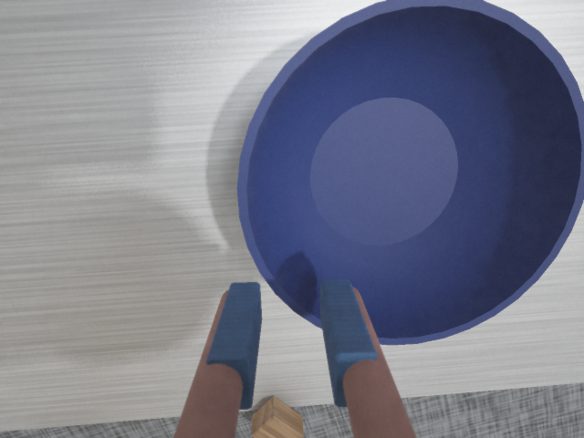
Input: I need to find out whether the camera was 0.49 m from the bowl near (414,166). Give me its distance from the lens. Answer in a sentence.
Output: The bowl near (414,166) sits about 0.14 m away.
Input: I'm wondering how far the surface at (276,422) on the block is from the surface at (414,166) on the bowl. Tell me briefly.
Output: roughly 0.13 m
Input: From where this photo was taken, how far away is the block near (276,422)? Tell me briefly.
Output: Around 0.17 m.
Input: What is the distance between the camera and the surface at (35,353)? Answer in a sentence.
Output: I'd say 0.17 m.
